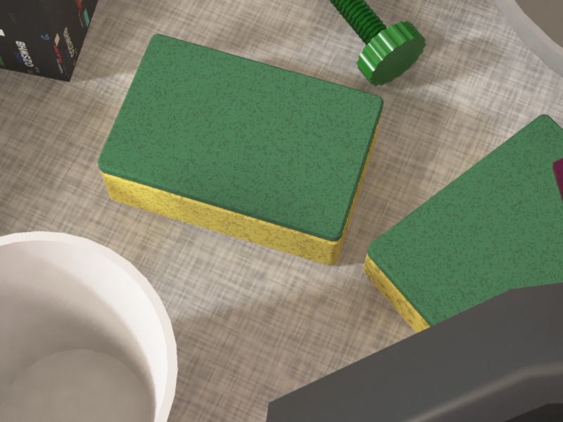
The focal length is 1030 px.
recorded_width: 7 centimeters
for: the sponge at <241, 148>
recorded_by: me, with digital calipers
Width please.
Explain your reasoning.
Actual size = 7.0 cm (your figure)
Answer: 7.0 cm
